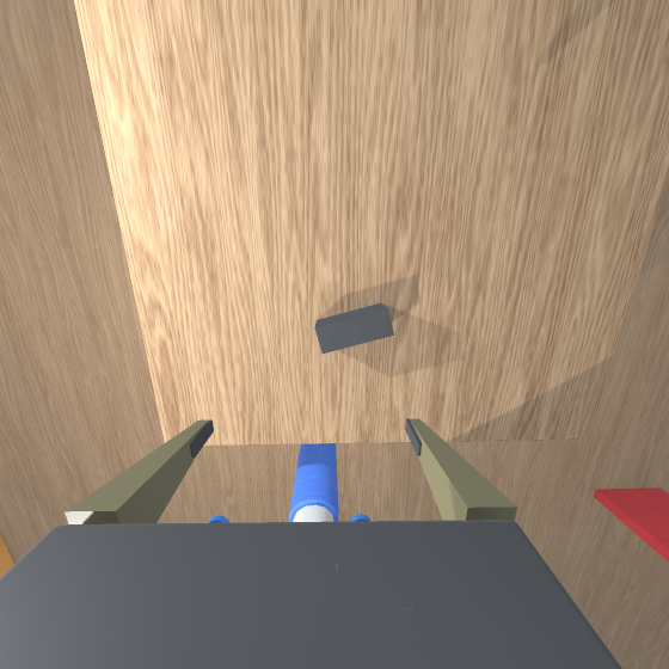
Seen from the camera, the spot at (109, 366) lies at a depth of 1.263 metres.
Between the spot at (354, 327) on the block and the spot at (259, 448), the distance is 1.323 metres.
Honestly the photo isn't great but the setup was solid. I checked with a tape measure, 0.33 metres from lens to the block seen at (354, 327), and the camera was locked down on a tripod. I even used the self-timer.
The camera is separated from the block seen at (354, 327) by 0.33 metres.
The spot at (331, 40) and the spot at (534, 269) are 0.386 metres apart.
